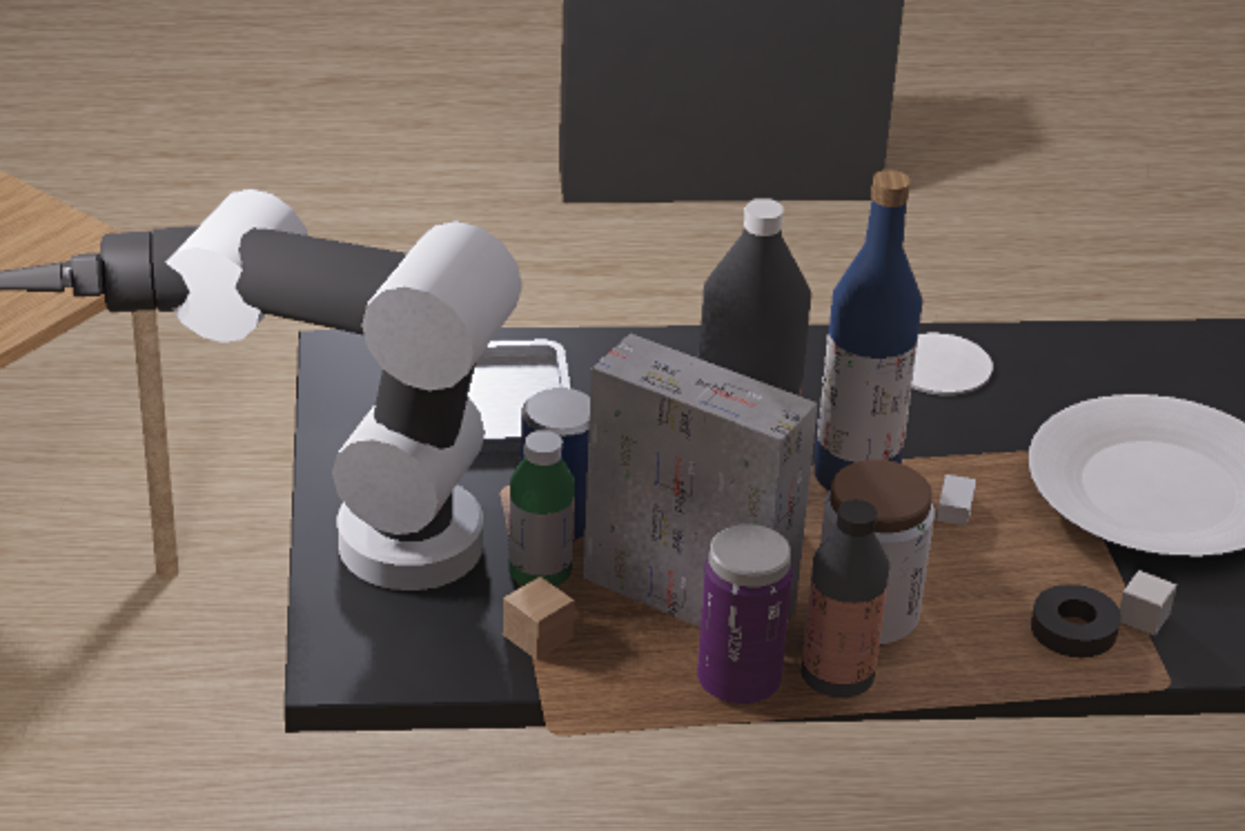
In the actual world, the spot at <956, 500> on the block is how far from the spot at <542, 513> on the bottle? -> 38 cm
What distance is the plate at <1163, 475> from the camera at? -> 231 cm
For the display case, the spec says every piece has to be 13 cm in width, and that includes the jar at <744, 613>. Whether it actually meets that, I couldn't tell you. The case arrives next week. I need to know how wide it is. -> 7 cm
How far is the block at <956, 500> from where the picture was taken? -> 225 cm
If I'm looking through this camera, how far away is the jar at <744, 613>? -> 200 cm
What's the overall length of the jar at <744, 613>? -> 14 cm
